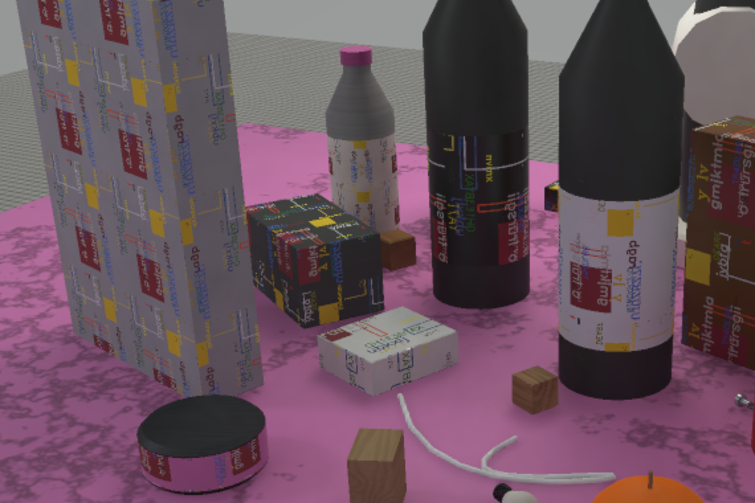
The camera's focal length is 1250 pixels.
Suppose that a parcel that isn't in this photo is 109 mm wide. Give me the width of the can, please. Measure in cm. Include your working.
Distance ≈ 82.1 cm
Edge pixels: (139, 453), (266, 435)
Span in pixels = sqrt((266 - 139)^2 + (453 - 435)^2) = 128 px
Real span = distance * span in pixels / focal length = 82.1 * 128 / 1250 = 8.4 cm
